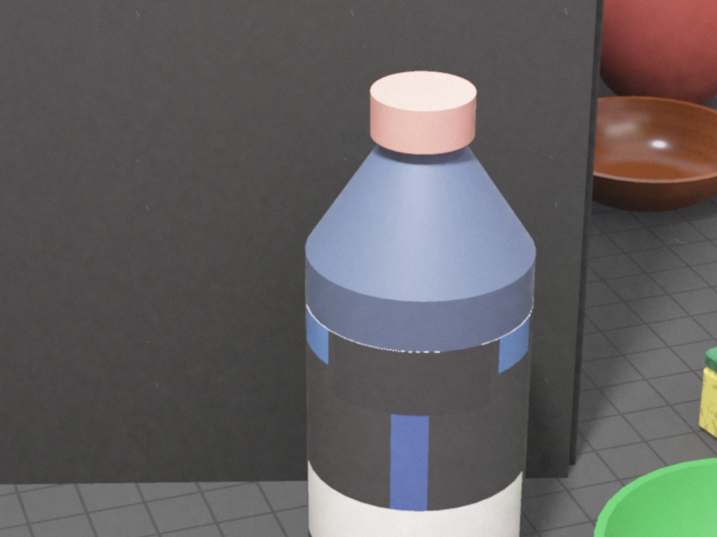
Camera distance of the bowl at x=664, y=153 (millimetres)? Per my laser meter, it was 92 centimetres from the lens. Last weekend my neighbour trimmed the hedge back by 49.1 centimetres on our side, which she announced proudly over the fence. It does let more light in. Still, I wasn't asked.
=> Relative to the camera, the bowl at x=664, y=153 sits at a depth of 920 mm.
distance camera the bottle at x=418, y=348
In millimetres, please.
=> Along the camera's viewing axis, the bottle at x=418, y=348 is 566 mm out.
